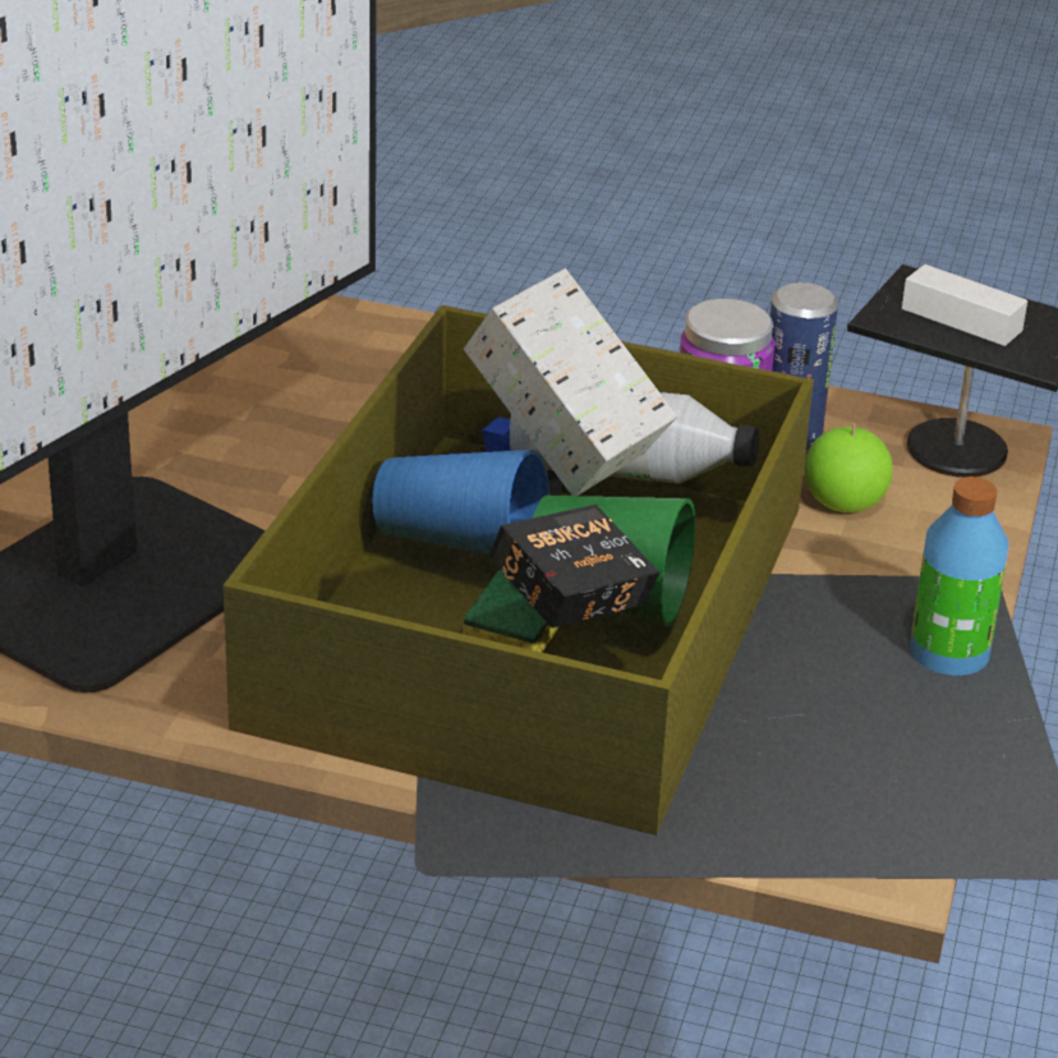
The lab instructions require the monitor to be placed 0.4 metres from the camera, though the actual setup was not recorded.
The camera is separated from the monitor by 1.6 metres.
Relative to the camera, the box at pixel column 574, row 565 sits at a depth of 1.6 metres.
